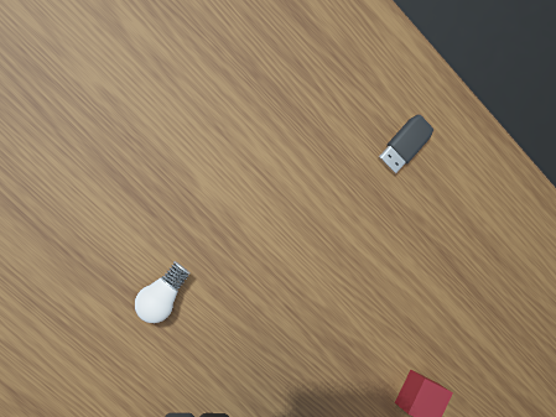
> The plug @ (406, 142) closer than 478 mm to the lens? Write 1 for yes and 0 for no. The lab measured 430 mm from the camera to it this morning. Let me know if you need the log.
1
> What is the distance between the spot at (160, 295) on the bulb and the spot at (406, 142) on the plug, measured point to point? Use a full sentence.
In the real scene, the spot at (160, 295) on the bulb and the spot at (406, 142) on the plug are separated by 252 mm, point to point.
